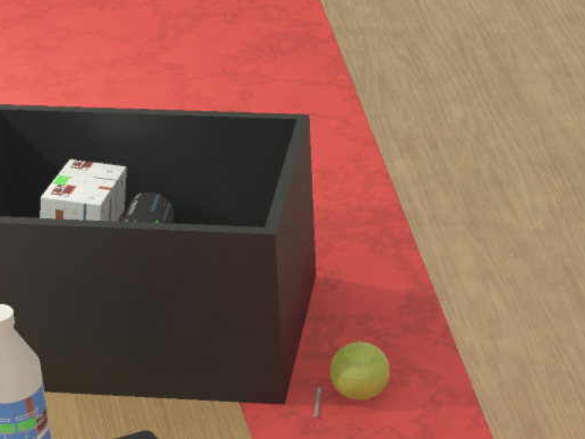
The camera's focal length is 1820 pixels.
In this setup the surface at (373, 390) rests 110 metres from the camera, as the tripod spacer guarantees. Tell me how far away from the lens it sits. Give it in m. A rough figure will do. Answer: About 2 metres, going by the photo. Is 110 metres a typo?
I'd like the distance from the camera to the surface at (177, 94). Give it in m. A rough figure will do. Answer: approx. 2.6 metres
